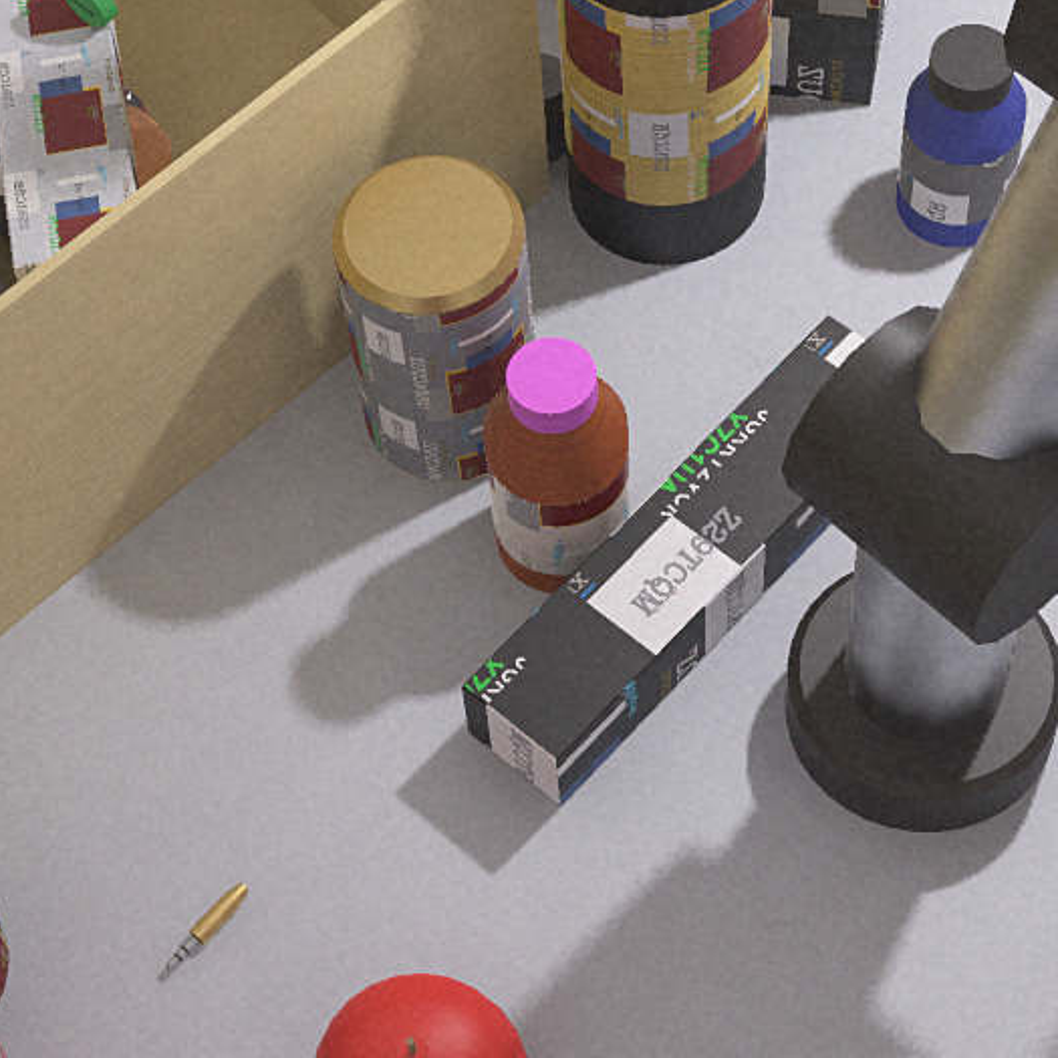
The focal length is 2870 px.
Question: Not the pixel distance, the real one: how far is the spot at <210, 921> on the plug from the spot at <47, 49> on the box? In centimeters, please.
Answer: Approximately 32 cm.

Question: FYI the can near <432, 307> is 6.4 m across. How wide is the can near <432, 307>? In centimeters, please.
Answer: That 6.4 m doesn't fit this picture. I'd estimate 6.4 cm.

